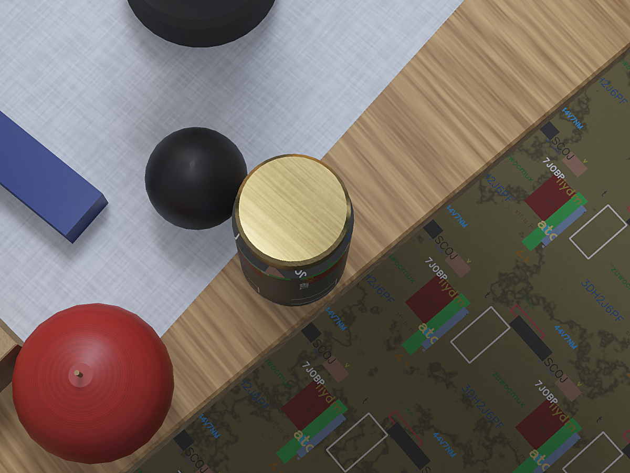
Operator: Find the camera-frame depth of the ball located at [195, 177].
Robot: 608 mm
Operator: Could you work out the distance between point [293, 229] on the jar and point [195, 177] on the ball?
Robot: 84 mm
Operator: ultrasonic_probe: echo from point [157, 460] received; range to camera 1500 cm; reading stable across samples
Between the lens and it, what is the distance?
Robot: I think there's been a mix-up: it looks like 1467 mm, not 1500 cm.
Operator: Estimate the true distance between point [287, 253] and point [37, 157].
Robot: 181 mm
